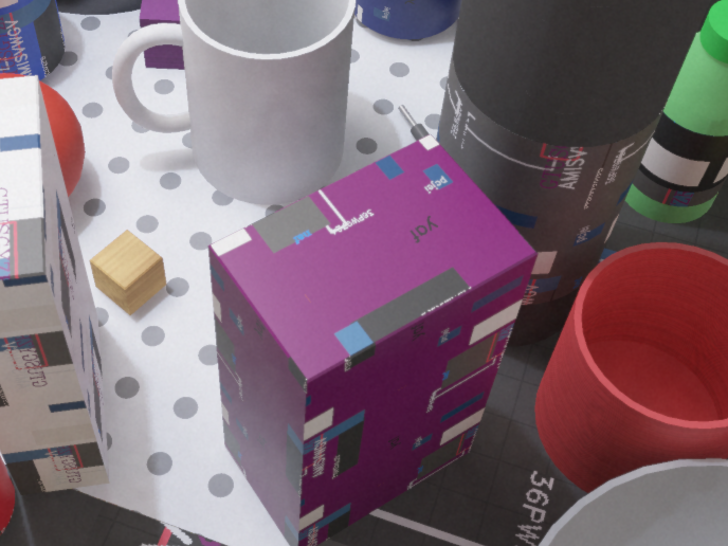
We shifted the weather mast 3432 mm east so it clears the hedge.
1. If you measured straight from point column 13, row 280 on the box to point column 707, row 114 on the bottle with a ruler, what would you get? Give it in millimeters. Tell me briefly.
Roughly 339 mm in a straight line.
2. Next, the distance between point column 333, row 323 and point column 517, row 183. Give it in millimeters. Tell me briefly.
Around 125 mm, point to point.
